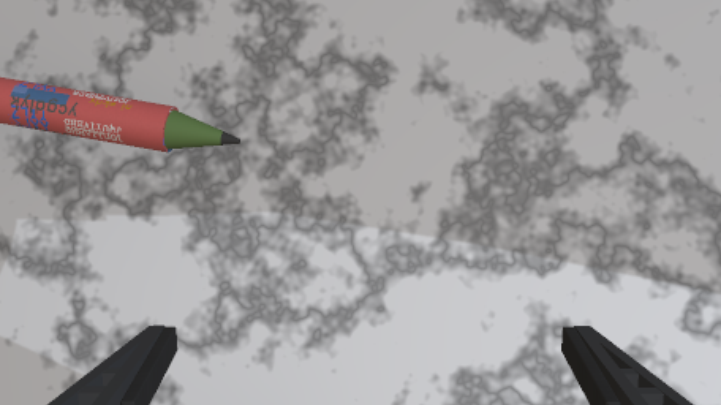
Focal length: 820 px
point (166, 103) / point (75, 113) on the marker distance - 2.7cm.
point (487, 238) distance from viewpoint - 24cm.
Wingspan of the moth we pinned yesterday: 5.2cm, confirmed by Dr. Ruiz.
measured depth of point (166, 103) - 25.1cm.
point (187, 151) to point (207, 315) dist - 5cm.
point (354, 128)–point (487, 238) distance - 5.1cm.
